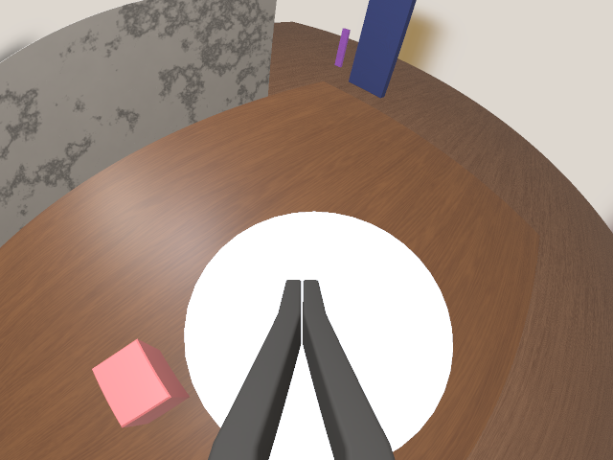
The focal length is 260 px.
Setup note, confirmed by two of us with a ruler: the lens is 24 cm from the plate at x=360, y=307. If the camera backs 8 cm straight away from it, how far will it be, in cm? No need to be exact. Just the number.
32

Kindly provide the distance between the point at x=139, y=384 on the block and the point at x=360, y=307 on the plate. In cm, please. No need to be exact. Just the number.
20

